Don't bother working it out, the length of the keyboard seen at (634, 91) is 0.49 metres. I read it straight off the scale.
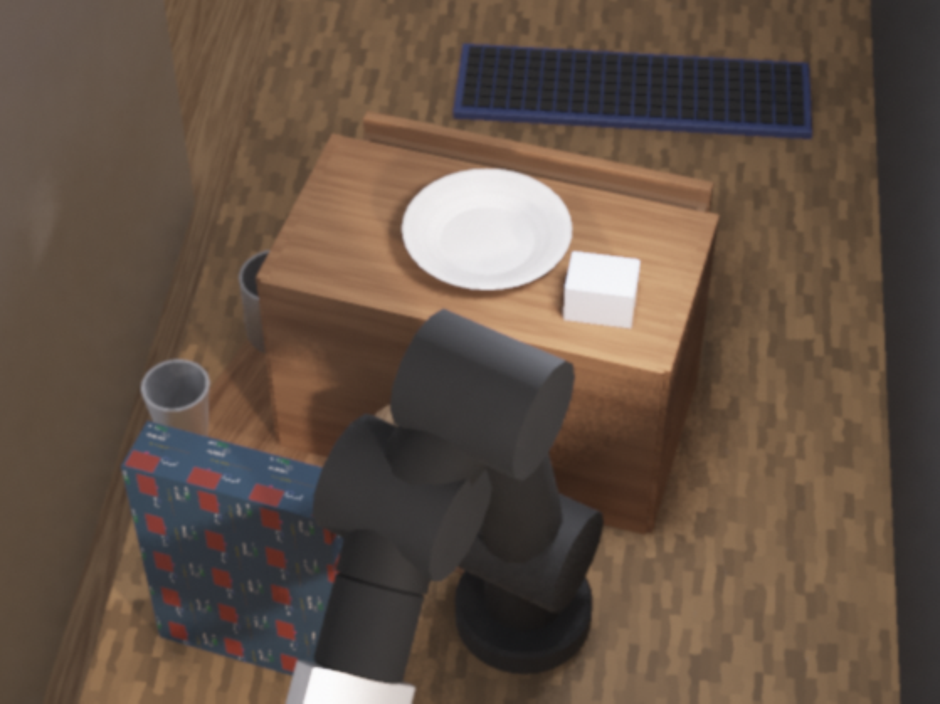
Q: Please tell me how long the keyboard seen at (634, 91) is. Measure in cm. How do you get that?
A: True span = 49.0 cm (your figure)
No estimate is needed, so the answer is 49.0 cm.
